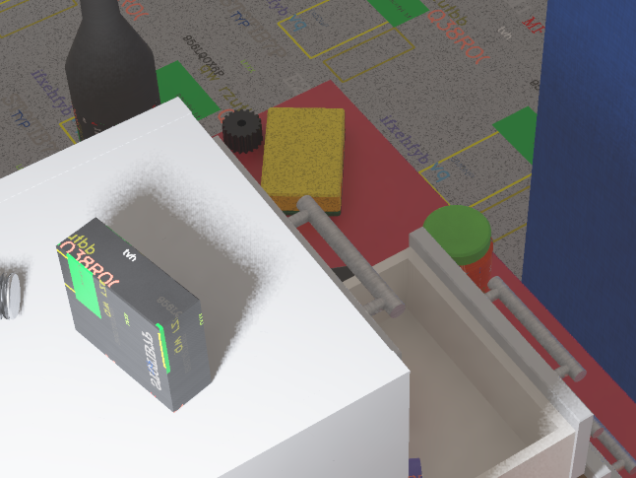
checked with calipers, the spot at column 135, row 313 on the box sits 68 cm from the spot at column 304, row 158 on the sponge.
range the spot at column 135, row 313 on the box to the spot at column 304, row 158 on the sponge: 68 cm
